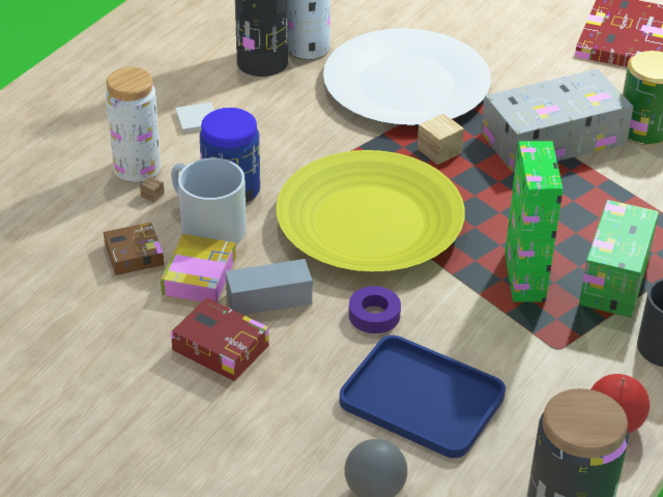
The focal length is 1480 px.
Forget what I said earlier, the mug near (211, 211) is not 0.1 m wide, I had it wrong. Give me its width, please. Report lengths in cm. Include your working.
Distance from the camera: about 183.4 cm
Endpoints: (180, 203), (244, 201)
Apparent size = sqrt((244 - 180)^2 + (203 - 201)^2) = 64 px
Real size = distance from the camera * apparent size / focal length = 183.4 * 64 / 1480 = 7.9 cm
